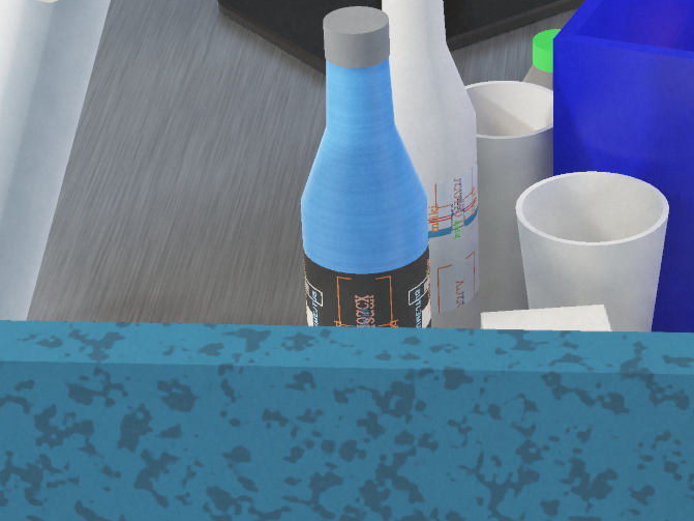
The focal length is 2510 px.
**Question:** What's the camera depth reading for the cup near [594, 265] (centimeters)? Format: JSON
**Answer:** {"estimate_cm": 121.4}

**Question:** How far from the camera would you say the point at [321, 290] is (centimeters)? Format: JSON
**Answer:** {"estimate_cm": 118.9}

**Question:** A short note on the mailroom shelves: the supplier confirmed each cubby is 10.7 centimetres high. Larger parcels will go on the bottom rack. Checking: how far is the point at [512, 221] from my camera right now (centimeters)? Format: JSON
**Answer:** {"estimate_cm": 131.8}

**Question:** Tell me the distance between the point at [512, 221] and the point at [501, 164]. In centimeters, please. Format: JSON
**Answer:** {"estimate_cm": 3.6}

